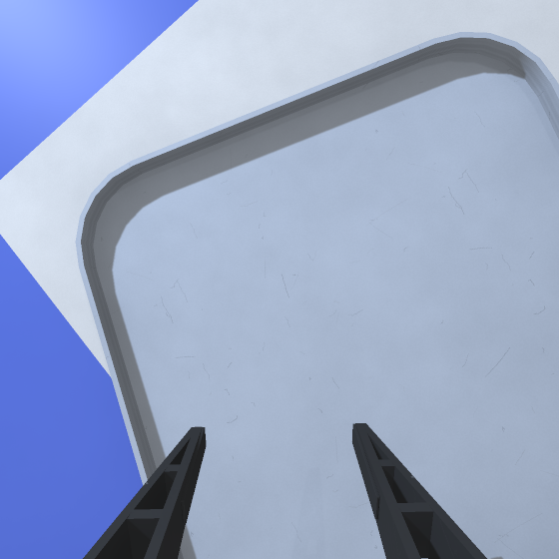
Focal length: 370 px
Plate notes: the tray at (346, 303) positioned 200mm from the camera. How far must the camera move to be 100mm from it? 100mm
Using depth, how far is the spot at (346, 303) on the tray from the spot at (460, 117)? about 121mm
